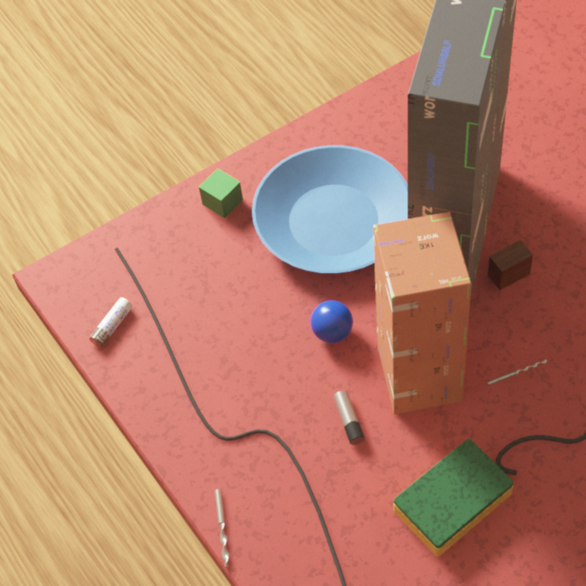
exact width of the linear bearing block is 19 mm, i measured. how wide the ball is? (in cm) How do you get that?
Distance ≈ 117.2 cm
Endpoints: (312, 312), (350, 331)
Apparent size = √((350 - 312)² + (331 - 312)²) = 42 px
Focal length ≈ 1270 px
True size = distance · apparent size / focal length = 117.2 · 42 / 1270 = 3.9 cm
